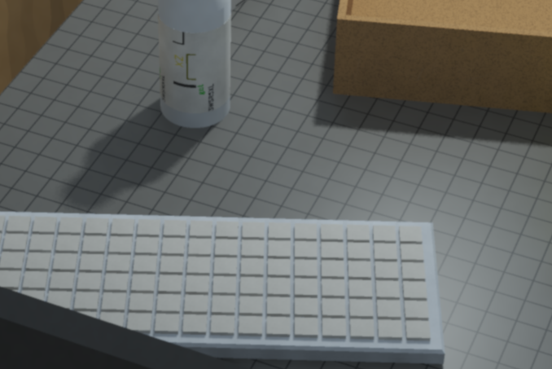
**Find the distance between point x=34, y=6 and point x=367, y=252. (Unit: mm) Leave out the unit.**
801

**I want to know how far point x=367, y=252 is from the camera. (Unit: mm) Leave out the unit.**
1198

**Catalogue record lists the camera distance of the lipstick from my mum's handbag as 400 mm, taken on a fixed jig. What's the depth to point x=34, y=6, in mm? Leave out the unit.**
1880

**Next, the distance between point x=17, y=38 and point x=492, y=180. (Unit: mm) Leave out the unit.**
752

